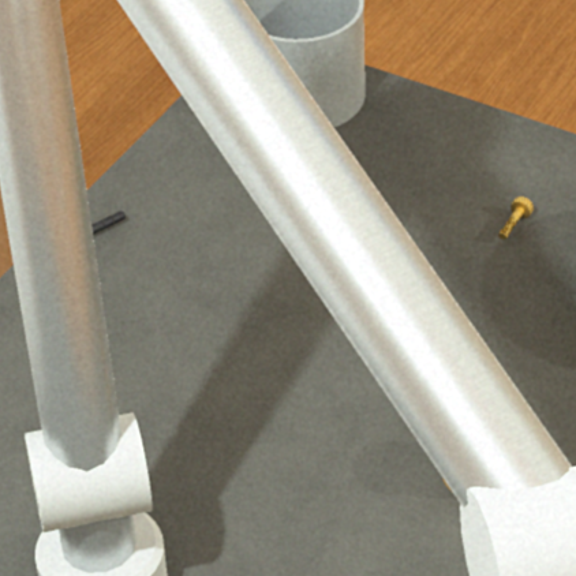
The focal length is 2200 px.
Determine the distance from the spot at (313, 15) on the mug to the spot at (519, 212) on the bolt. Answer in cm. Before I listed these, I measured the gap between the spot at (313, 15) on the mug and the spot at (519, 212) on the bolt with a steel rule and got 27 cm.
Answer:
I get 27 cm.
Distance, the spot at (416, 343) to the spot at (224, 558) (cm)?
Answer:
Straight line: 54.7 cm.
